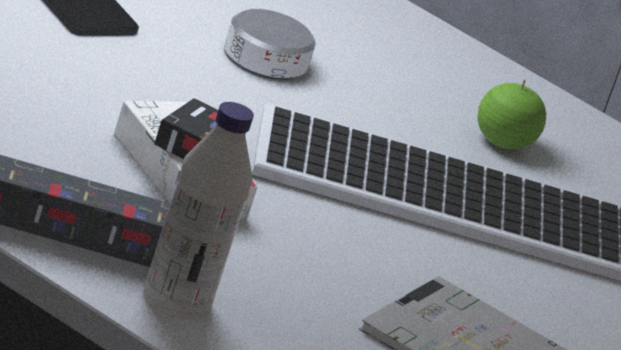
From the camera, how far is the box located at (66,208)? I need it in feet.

10.8 feet.

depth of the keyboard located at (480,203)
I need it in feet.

11.7 feet.

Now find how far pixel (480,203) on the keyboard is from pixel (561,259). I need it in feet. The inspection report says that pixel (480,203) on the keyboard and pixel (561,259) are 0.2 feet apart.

0.2 feet.

